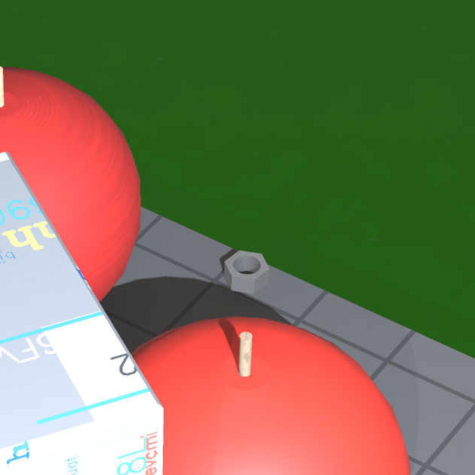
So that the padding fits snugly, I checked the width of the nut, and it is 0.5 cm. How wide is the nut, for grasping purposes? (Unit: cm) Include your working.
Physical span = 0.5 cm (your figure)
So the width is 0.5 cm.
